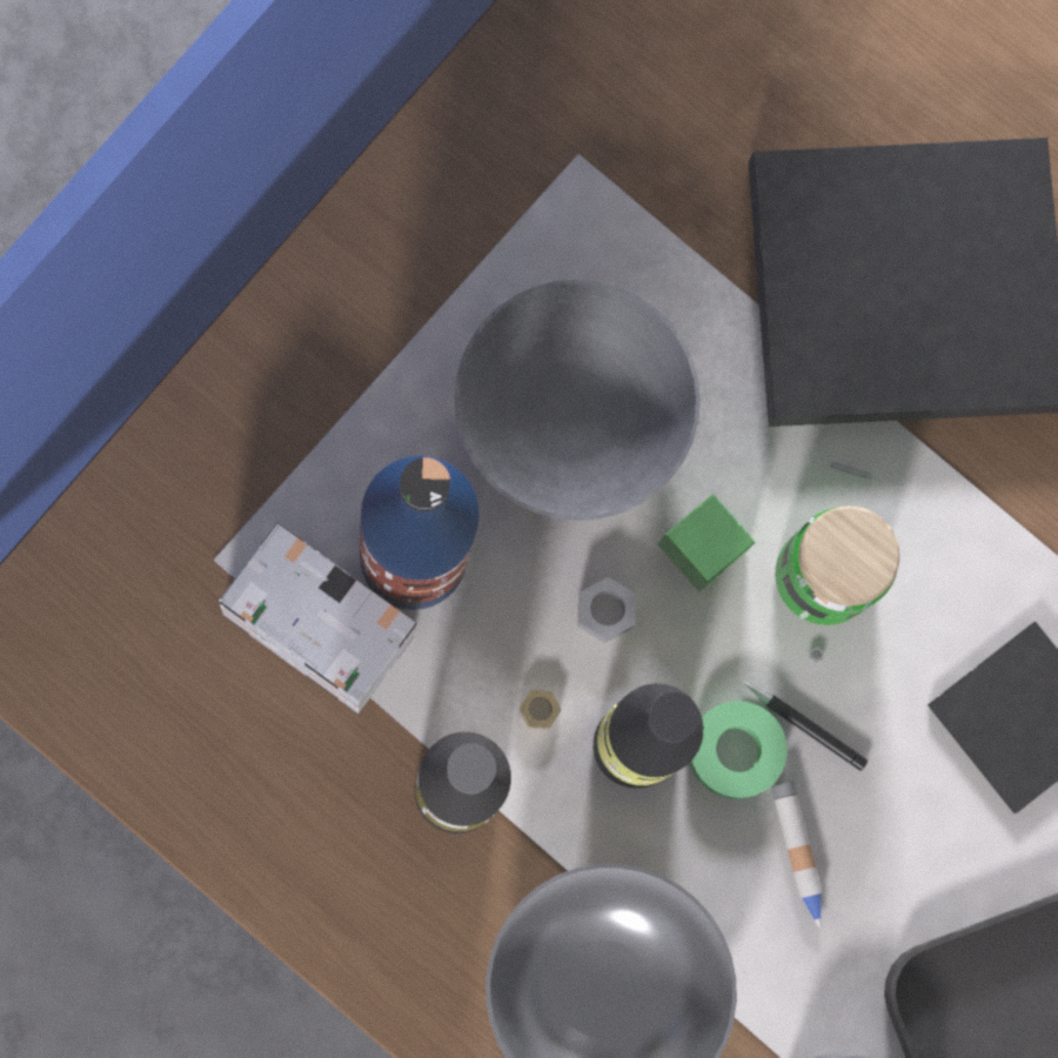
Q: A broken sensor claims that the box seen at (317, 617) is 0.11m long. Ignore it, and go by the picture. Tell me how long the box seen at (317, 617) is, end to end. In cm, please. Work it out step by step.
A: Depth ≈ 179.6 cm
Edge pixels: (246, 565), (390, 669)
Apparent size = √((390 - 246)² + (669 - 565)²) = 178 px
Focal length ≈ 2660 px
Actual size = depth · apparent size / focal length = 179.6 · 178 / 2660 = 12.0 cm
